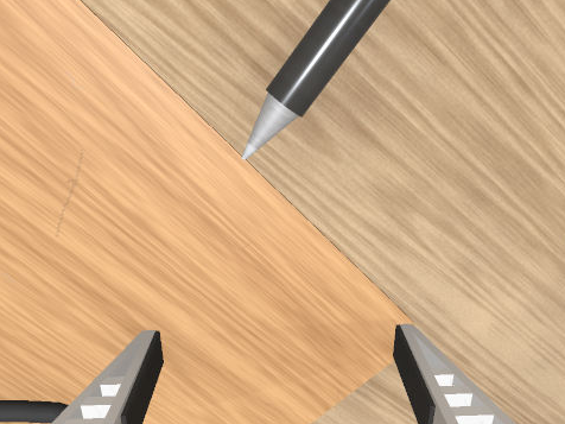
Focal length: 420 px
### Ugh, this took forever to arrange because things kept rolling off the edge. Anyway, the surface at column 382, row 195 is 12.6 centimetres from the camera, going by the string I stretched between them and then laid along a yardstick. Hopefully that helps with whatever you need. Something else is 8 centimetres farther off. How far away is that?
20.6 centimetres

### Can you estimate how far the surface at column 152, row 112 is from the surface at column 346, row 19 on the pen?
5.6 centimetres

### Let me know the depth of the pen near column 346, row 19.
9.7 centimetres

